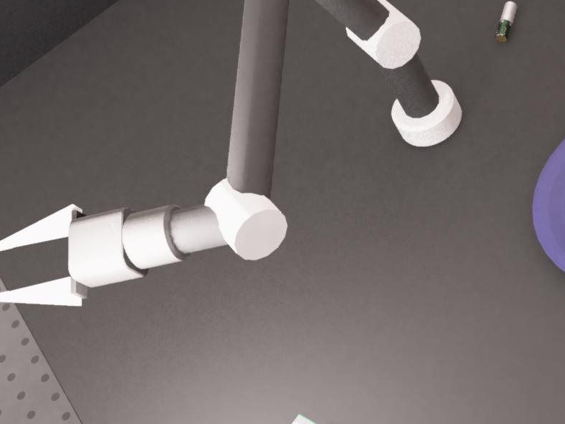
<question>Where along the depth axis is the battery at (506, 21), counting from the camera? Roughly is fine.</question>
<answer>1.9 meters, roughly.</answer>
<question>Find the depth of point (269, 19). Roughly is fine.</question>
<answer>I'd estimate 1.6 meters.</answer>
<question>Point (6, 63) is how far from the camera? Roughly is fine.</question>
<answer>Estimated at 2.2 meters.</answer>
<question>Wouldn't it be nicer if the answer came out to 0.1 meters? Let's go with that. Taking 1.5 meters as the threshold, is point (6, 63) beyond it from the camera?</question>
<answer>Yes.</answer>
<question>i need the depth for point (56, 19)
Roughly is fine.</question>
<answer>Roughly 2.2 meters from the viewpoint.</answer>
